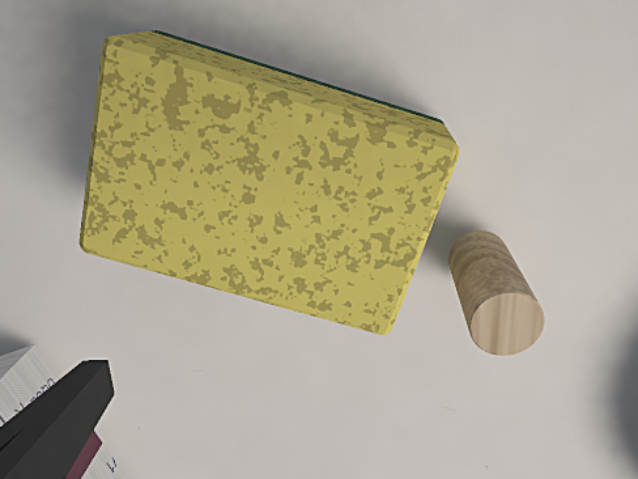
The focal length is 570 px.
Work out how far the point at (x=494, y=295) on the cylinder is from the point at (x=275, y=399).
111 millimetres
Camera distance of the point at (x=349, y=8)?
172 millimetres
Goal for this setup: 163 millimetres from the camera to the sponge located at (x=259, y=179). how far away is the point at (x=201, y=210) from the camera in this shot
161 millimetres
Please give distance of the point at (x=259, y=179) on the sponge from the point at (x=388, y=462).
142 millimetres
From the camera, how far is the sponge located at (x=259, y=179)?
156 millimetres
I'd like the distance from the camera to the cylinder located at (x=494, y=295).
153 millimetres
